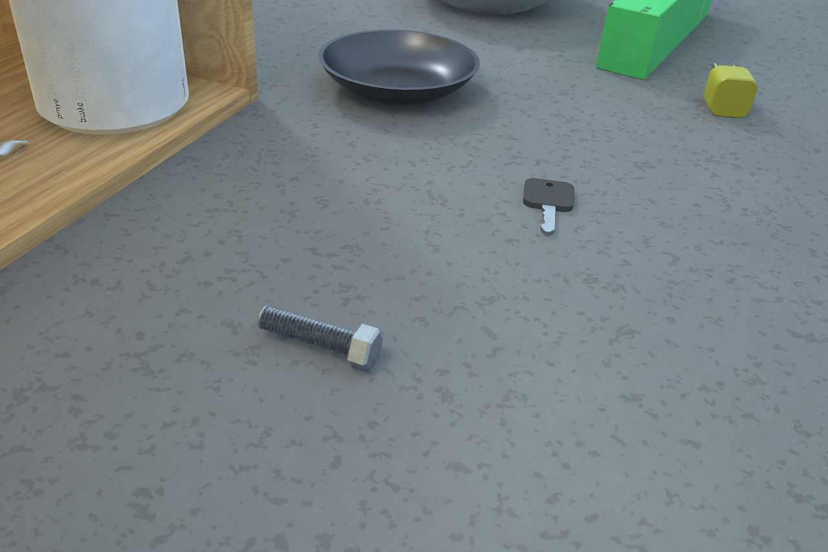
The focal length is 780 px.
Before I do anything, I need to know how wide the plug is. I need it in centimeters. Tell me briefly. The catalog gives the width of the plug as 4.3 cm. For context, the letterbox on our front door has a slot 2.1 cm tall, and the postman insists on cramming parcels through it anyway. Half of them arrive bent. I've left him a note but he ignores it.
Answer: Measured across, the plug comes to 4.3 cm.
